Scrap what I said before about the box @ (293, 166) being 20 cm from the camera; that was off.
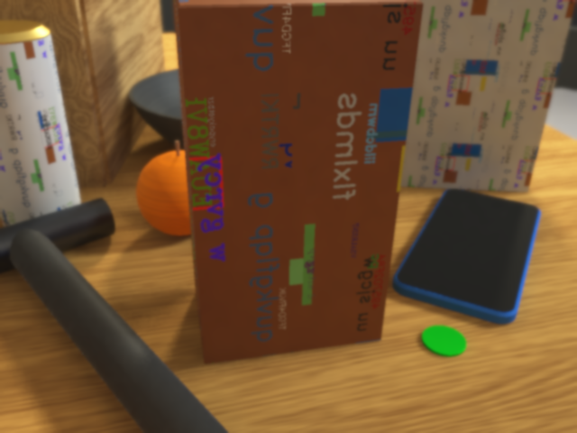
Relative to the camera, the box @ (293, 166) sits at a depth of 24 cm.
